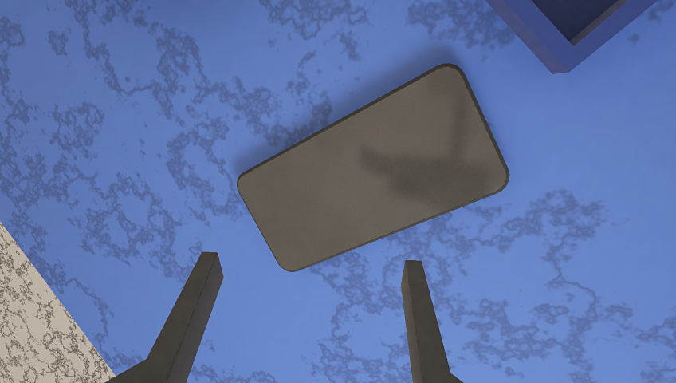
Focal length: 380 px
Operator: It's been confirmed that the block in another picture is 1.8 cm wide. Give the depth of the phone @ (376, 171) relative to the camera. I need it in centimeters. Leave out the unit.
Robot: 21.9
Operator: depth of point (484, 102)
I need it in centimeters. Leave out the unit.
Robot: 20
